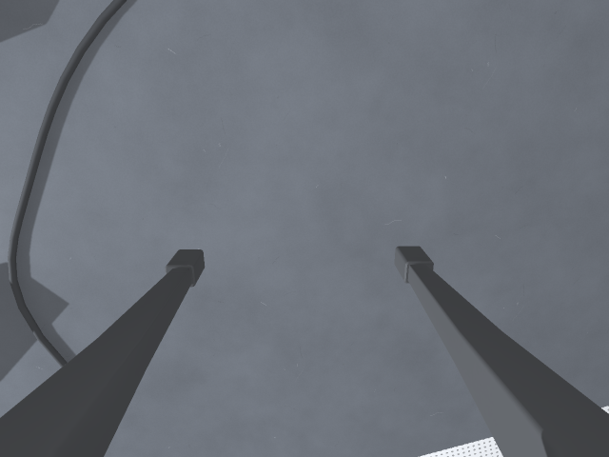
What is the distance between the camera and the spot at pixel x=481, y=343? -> 0.085 m
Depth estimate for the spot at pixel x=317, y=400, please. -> 0.306 m
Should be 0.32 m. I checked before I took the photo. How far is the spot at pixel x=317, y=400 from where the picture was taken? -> 0.32 m
